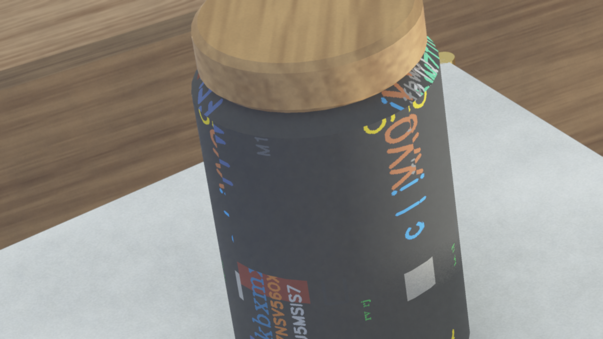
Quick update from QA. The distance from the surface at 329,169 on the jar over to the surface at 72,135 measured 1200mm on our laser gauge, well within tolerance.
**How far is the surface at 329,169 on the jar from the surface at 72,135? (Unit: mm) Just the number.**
1200

